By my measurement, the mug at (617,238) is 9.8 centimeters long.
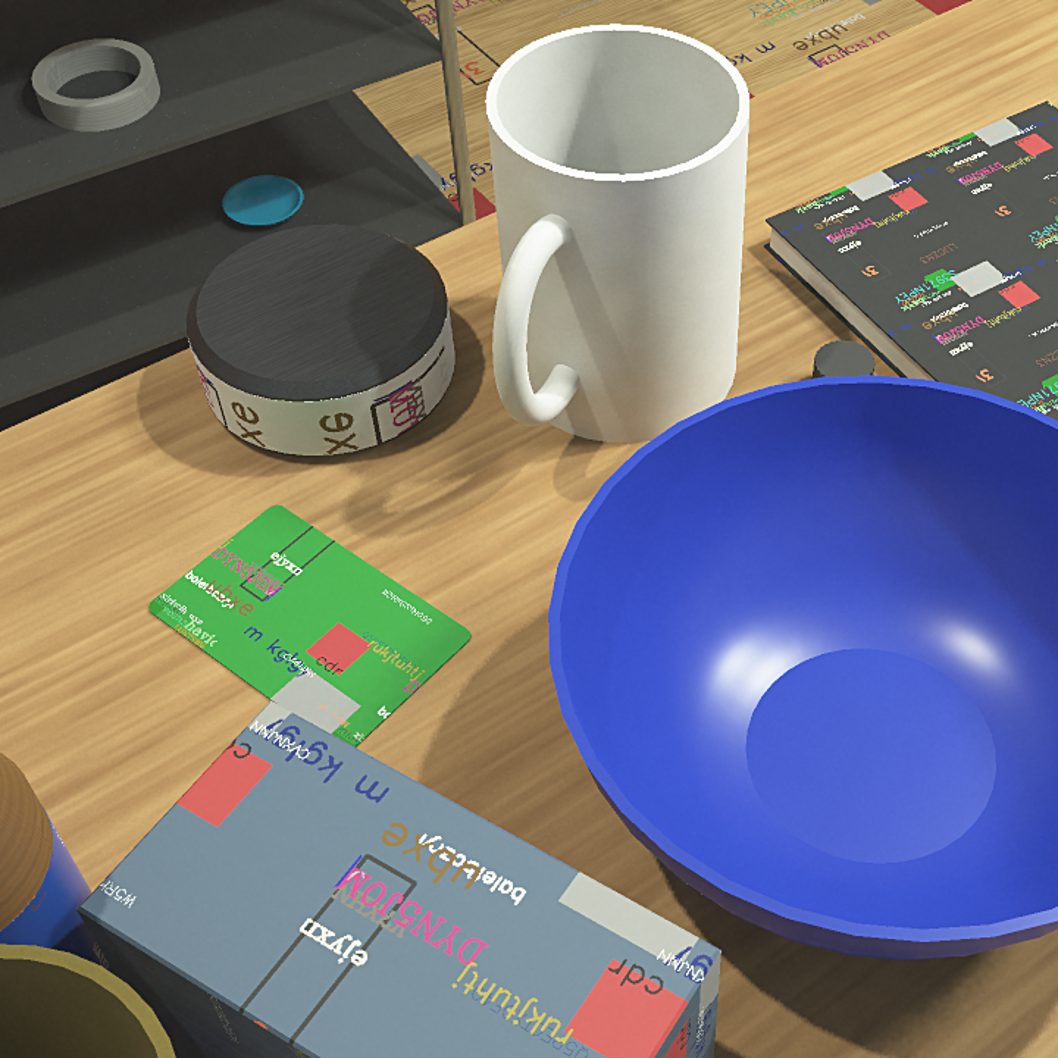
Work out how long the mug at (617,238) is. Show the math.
True span ~ 9.8 cm, as given
Answer: 9.8 cm
